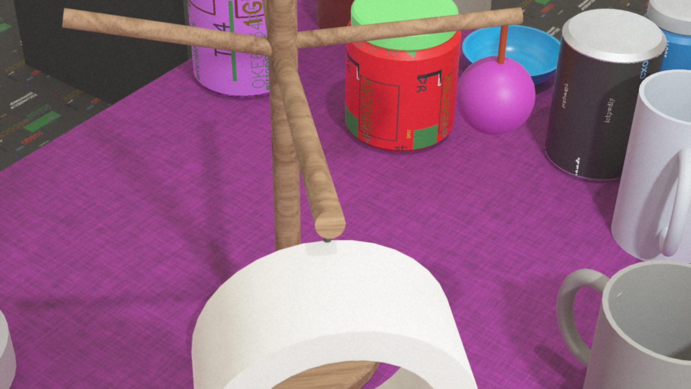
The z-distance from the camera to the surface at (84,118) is 252.7 centimeters.
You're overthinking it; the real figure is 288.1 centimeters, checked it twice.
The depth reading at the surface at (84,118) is 288.1 centimeters.
